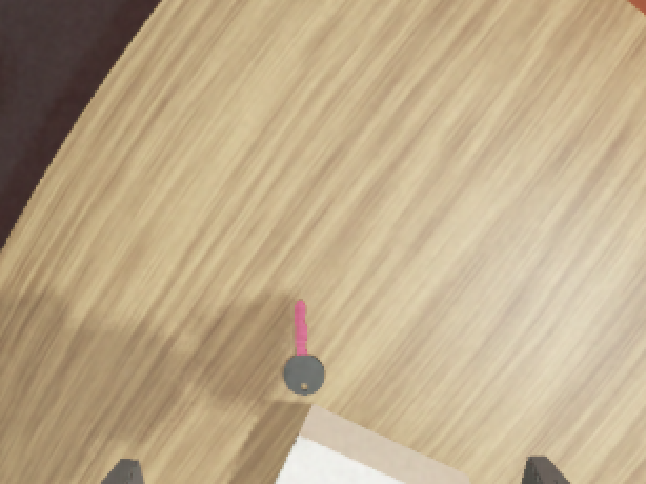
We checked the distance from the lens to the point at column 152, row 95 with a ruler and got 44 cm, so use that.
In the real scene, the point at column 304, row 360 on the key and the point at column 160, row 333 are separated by 11 cm, point to point.
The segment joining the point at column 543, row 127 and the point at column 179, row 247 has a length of 28 cm.
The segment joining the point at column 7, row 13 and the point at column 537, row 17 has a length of 75 cm.
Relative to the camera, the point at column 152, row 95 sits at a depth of 44 cm.
